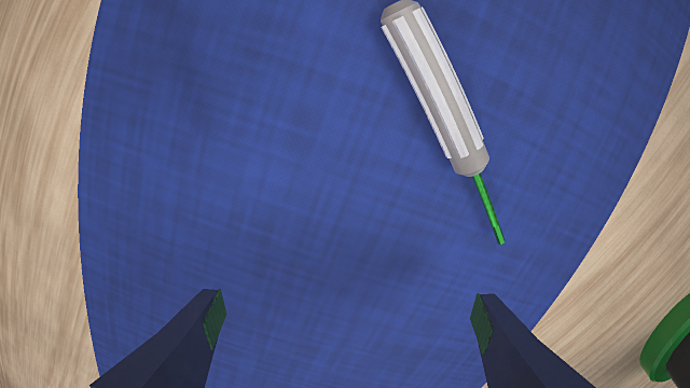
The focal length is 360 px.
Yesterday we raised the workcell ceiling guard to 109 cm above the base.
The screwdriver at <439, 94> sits 11.1 cm from the camera.
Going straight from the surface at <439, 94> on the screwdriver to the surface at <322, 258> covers 8.5 cm.
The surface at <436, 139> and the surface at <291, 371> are 14.9 cm apart.
